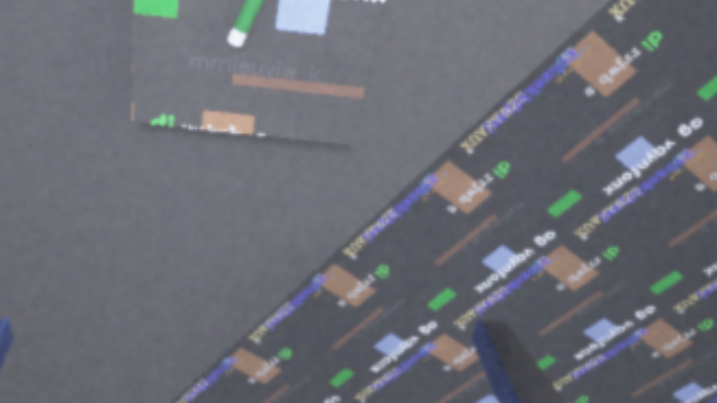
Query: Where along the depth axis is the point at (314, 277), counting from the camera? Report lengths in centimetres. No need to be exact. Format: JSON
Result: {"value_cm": 146}
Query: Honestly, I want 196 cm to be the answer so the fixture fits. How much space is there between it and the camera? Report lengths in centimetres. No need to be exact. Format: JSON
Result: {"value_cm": 146}
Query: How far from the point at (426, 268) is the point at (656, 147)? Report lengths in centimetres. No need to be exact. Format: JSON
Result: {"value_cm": 54}
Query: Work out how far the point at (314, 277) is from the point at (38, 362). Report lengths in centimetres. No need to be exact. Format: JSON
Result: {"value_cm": 93}
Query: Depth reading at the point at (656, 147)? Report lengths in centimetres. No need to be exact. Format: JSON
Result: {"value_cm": 136}
